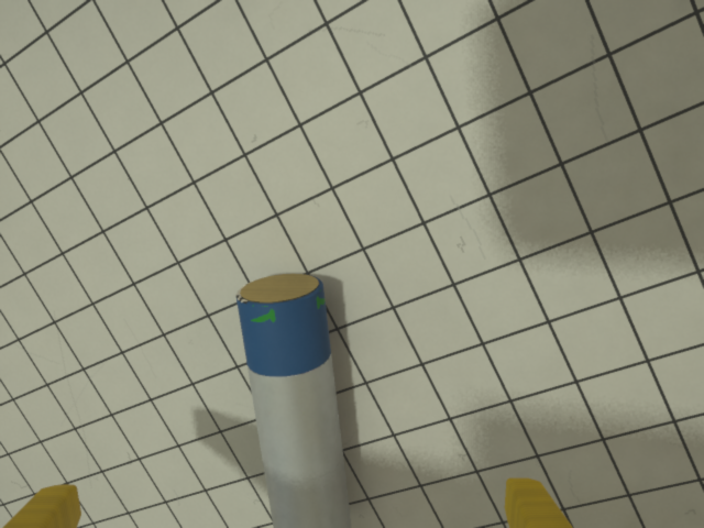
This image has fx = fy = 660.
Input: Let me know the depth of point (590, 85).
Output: around 9 centimeters
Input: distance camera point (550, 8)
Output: around 9 centimeters
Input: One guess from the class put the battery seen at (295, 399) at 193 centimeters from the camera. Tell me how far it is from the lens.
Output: around 11 centimeters
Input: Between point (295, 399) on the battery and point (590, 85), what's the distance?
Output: around 6 centimeters
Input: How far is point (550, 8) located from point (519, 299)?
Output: around 4 centimeters
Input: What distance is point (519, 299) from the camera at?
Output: around 10 centimeters
